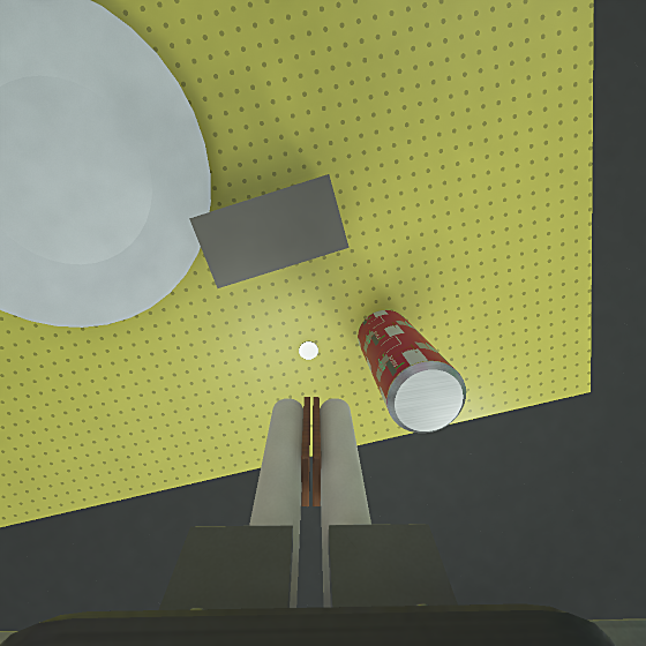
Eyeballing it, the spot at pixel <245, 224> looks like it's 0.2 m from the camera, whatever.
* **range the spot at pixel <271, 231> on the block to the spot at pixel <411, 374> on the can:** 0.136 m.
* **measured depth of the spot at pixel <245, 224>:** 0.245 m.
